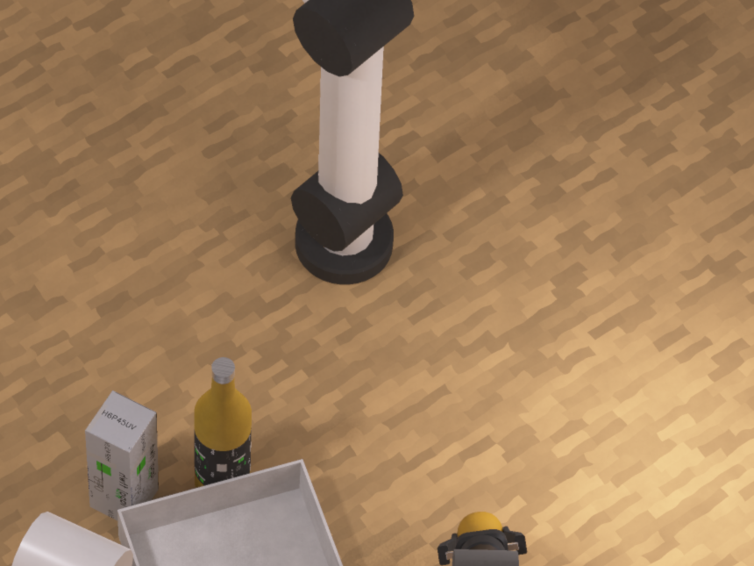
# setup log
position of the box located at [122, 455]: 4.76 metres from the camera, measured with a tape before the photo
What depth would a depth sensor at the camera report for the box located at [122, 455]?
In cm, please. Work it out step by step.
Distance = 476.0 cm (from the question)
So the depth is 476.0 cm.
